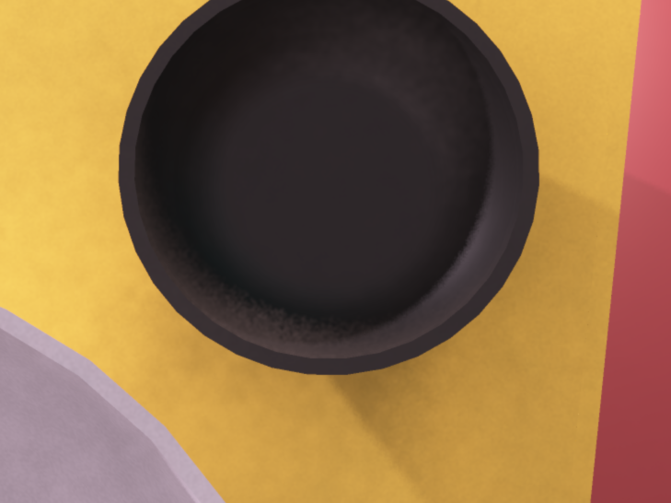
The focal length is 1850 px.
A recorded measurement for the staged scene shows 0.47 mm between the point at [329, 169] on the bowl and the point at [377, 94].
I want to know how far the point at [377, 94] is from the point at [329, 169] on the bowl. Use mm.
0.47 mm can't be right. It looks like about 18 mm.
